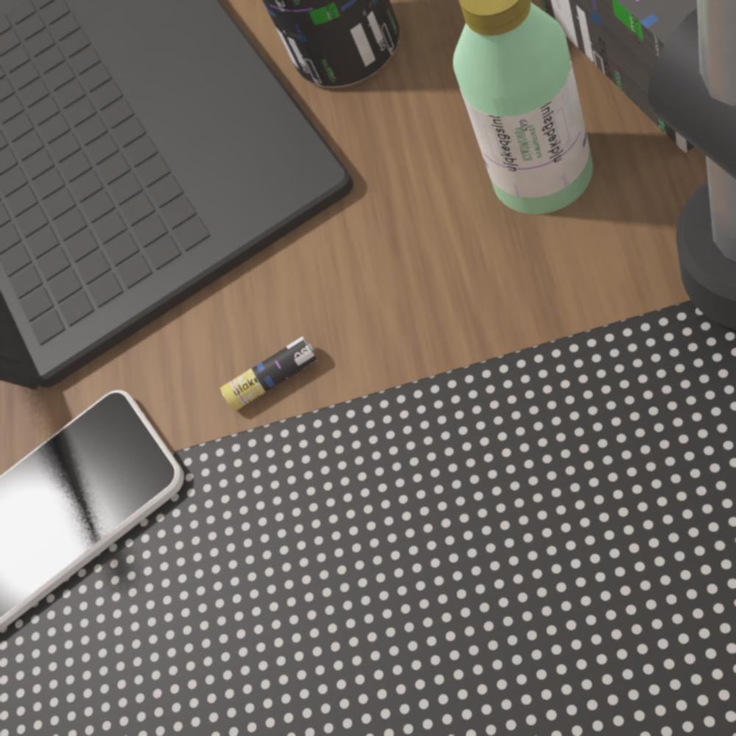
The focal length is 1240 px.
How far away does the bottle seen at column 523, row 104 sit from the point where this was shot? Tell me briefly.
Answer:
The depth of the bottle seen at column 523, row 104 is 56.6 centimetres.
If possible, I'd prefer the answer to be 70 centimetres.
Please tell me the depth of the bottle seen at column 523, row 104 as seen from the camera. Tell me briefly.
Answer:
The camera is separated from the bottle seen at column 523, row 104 by 56.6 centimetres.
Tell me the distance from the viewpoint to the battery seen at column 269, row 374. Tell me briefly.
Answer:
The camera is separated from the battery seen at column 269, row 374 by 62.6 centimetres.
